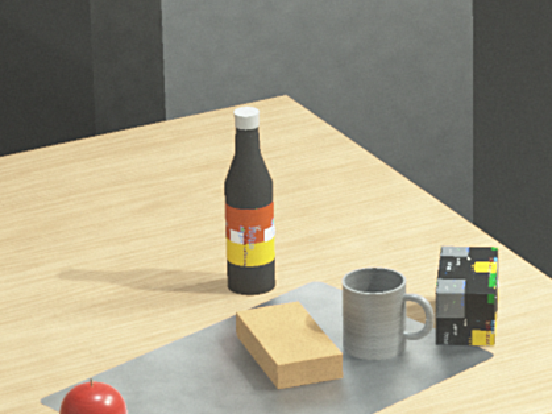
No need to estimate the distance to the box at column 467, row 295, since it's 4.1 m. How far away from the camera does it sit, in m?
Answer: According to the information above, 4.1 m.
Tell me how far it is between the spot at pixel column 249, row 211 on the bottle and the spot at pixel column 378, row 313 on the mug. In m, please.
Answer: I get 0.24 m.
